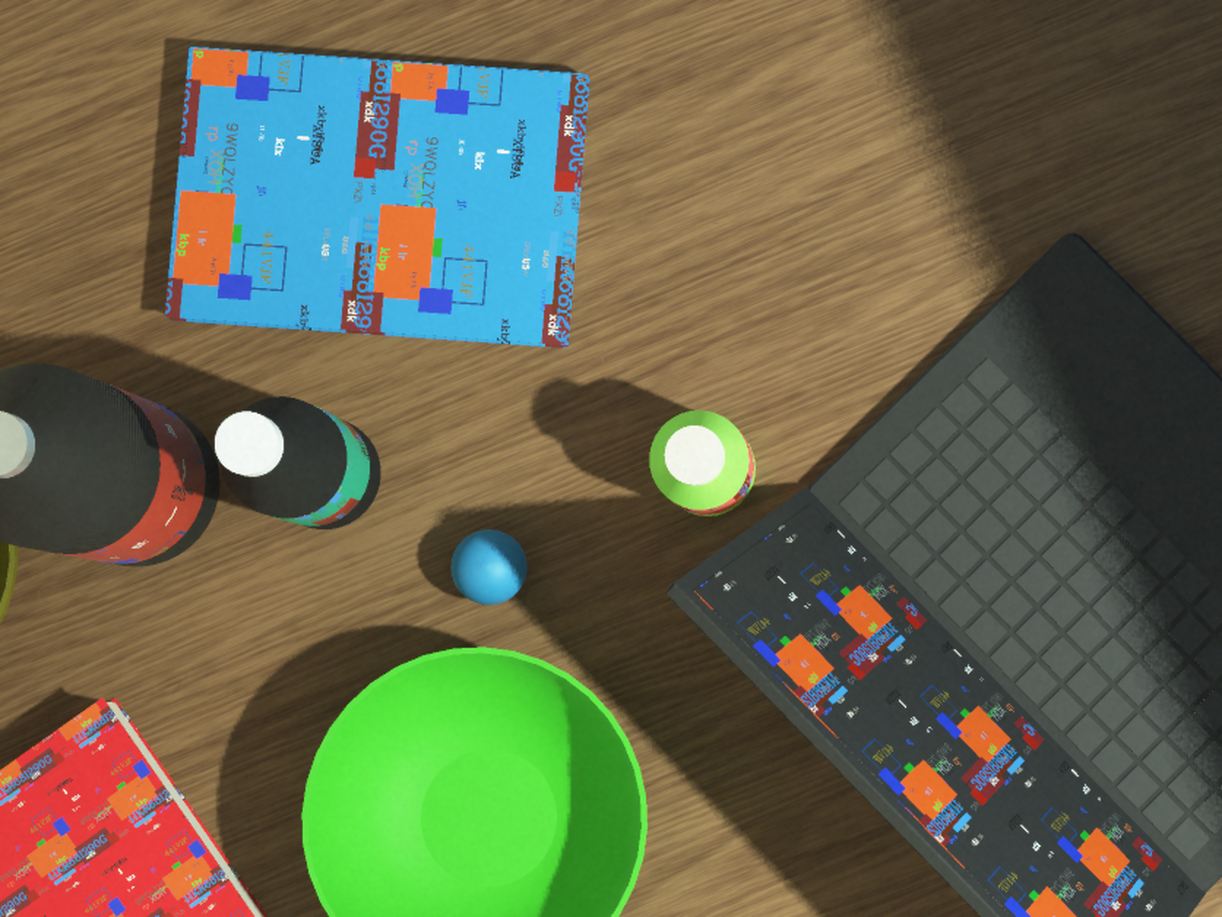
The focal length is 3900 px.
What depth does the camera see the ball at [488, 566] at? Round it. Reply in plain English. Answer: It's roughly 204 centimetres from the lens.
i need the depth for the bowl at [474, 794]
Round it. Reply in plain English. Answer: Close to 207 centimetres.
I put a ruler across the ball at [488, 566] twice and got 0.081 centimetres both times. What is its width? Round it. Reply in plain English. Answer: I think there's been a mix-up: it looks like 4 centimetres, not 0.081 centimetres.
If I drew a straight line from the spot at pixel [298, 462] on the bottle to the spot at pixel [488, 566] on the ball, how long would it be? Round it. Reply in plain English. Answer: I get 16 centimetres.
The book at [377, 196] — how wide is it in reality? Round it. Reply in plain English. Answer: Probably around 15 centimetres.
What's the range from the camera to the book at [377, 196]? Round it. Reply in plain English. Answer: About 209 centimetres.
